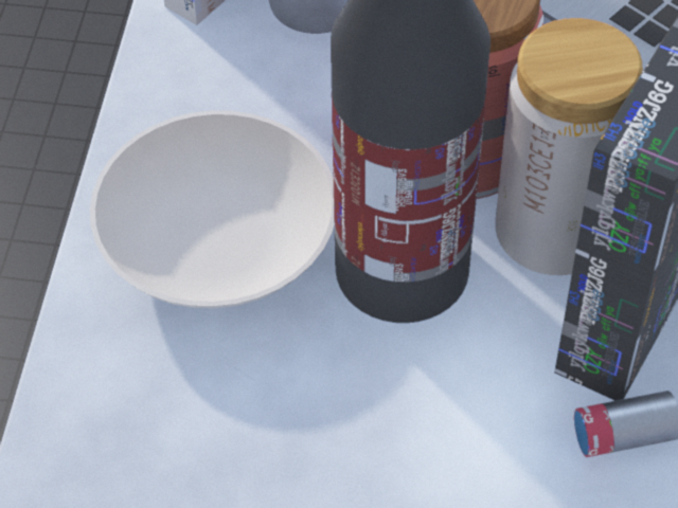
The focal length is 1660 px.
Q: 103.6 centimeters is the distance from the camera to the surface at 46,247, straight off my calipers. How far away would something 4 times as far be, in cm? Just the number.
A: 414.4
